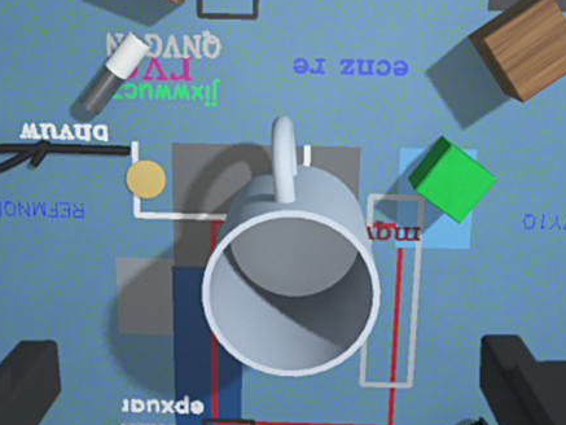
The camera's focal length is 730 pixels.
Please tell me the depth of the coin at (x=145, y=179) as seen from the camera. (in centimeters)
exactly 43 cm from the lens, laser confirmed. 43 cm
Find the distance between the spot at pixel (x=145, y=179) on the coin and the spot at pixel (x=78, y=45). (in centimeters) 8 cm
